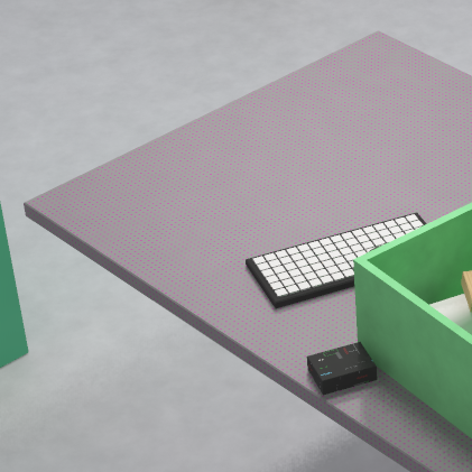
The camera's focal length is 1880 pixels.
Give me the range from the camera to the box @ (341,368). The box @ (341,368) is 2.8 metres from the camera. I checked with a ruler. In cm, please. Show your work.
Distance from the camera = 280.0 cm (as stated)
So the depth is 280.0 cm.
